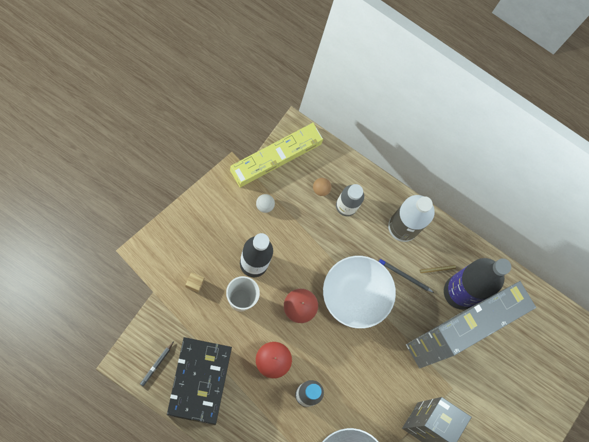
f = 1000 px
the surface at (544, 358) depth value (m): 2.1
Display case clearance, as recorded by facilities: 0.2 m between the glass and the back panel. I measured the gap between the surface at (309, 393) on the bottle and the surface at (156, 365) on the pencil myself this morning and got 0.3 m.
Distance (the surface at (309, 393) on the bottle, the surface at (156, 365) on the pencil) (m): 0.3
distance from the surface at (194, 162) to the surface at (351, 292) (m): 1
